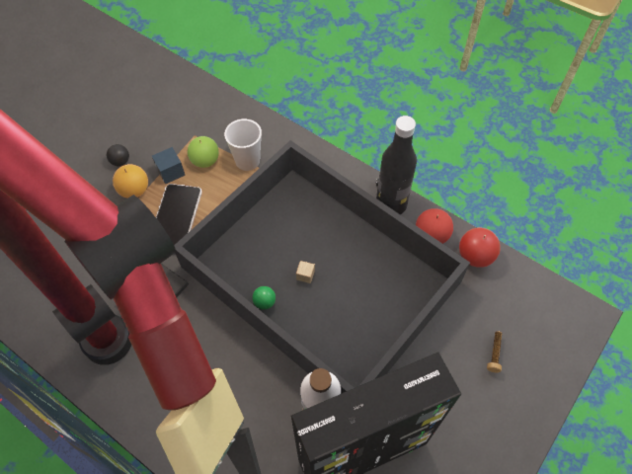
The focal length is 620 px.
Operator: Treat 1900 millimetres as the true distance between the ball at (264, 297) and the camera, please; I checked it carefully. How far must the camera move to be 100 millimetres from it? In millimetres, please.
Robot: 1800
